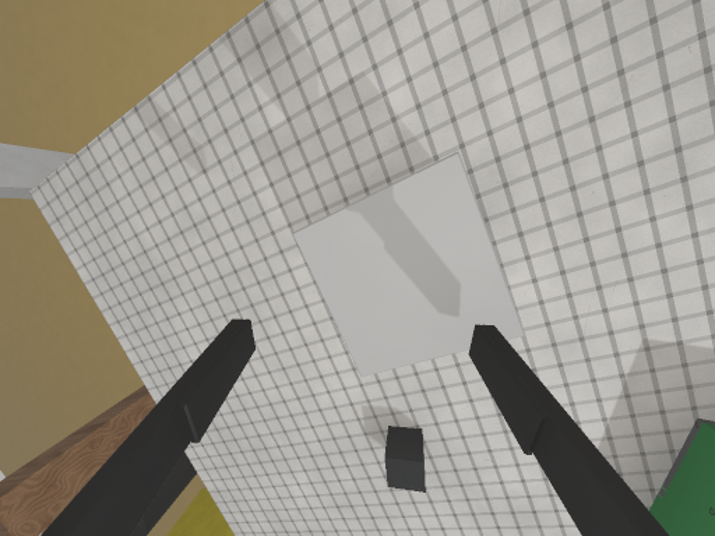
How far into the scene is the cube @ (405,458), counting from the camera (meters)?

0.176 meters

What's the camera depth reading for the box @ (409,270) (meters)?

0.108 meters

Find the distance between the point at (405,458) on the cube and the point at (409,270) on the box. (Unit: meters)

0.152 meters

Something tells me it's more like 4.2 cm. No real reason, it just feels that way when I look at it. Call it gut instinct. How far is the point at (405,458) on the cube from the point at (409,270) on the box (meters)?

0.152 meters

